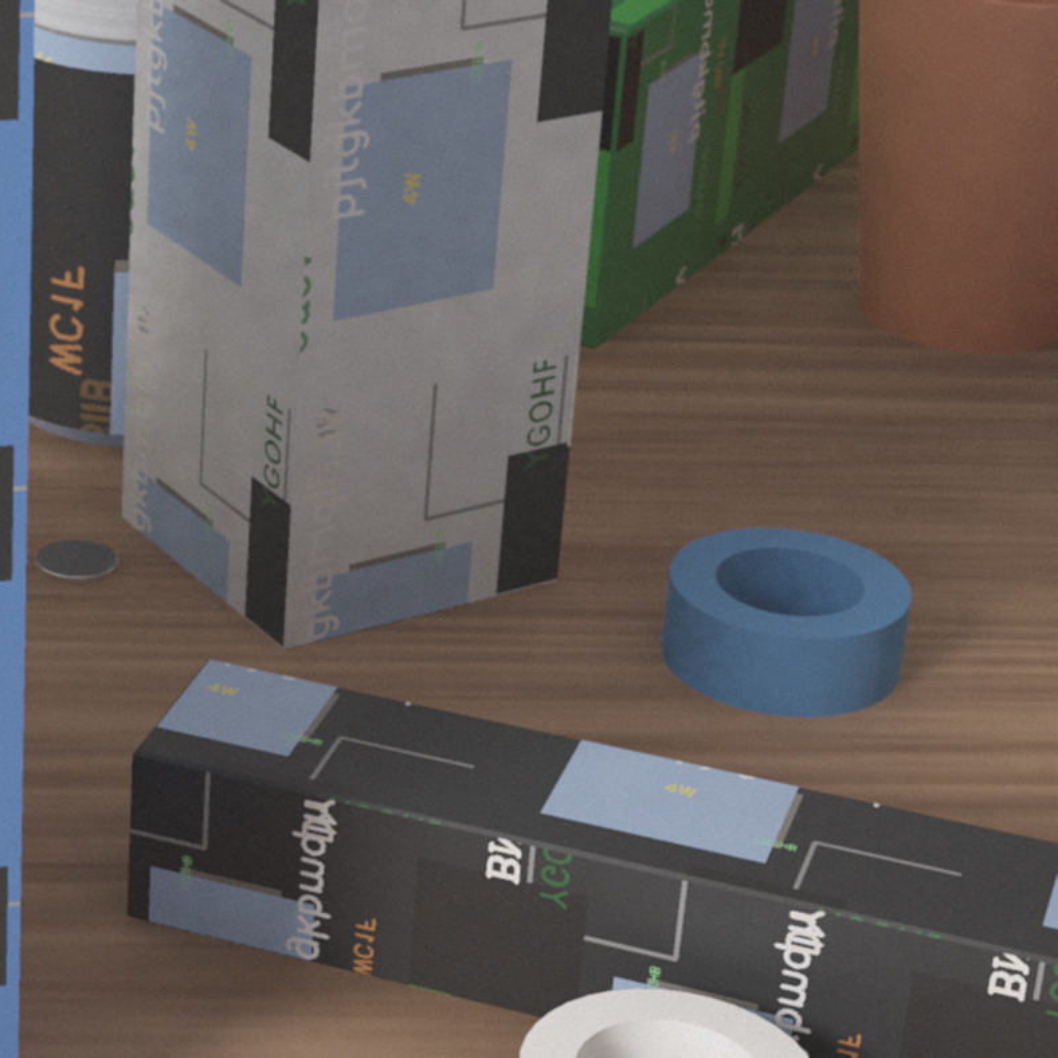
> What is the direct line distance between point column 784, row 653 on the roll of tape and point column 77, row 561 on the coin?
6.3 in
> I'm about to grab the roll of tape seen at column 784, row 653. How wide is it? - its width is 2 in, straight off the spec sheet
2 in
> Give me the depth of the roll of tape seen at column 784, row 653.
28.5 in
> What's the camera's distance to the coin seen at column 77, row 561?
30.7 in
